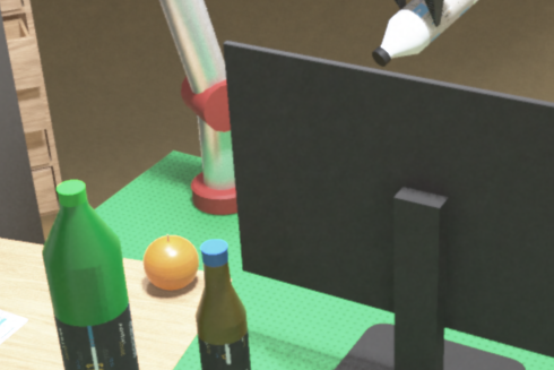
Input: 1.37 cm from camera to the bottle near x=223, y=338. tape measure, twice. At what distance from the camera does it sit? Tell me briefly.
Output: It looks closer to 1.37 m, so I'd double-check that 1.37 cm.
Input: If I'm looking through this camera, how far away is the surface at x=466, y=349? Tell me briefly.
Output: It's about 1.51 m away.
